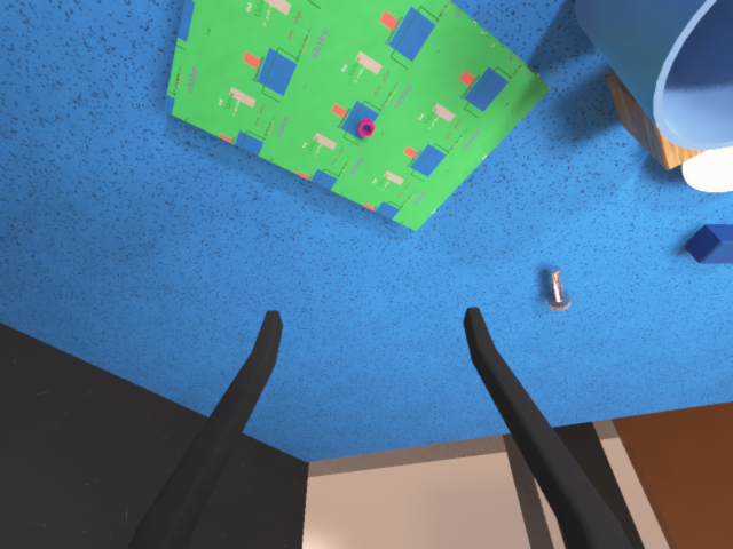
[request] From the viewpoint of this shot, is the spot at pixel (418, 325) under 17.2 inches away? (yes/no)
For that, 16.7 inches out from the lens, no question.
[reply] Yes
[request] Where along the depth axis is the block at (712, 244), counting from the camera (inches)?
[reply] 11.9
